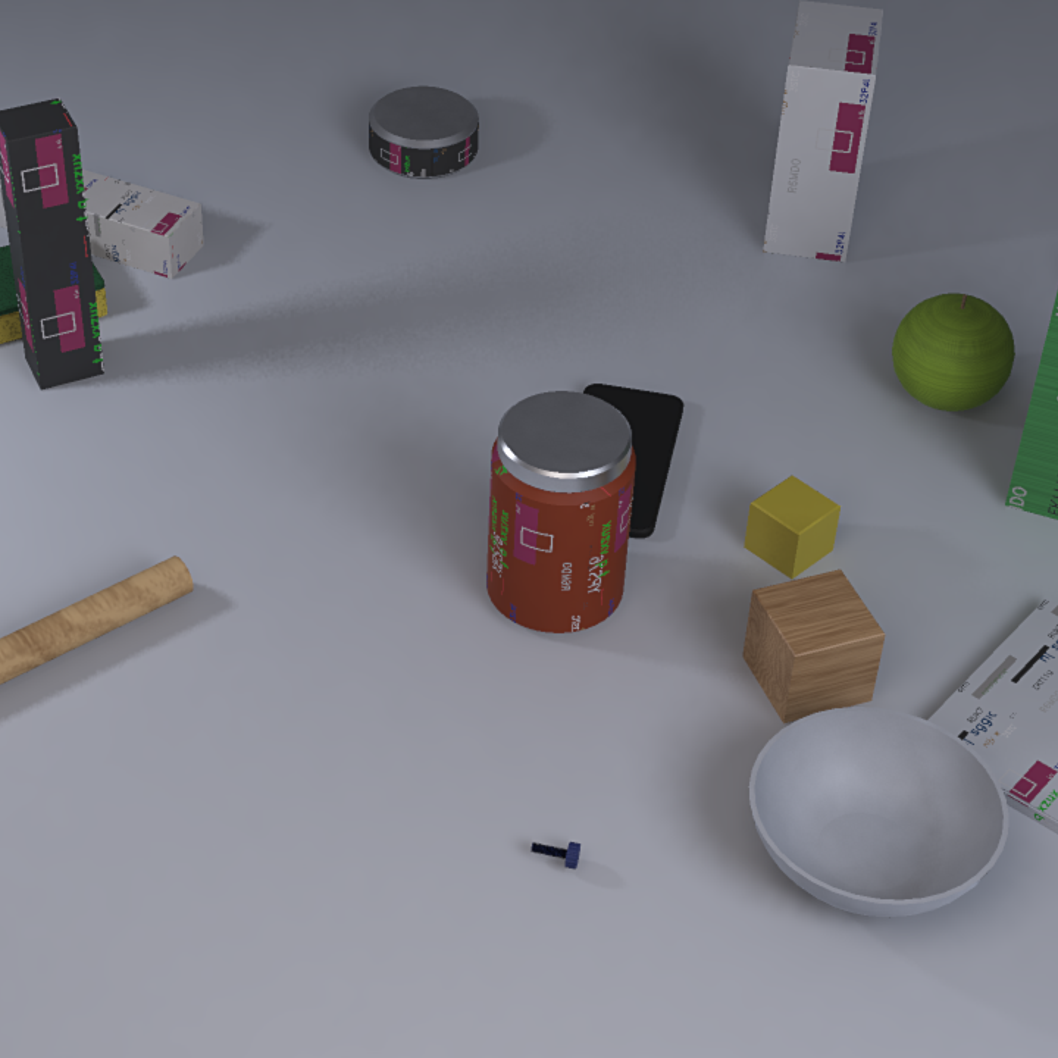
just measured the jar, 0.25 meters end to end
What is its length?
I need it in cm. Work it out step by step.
Real span ~ 25.0 cm (your figure)
Answer: 25.0 cm
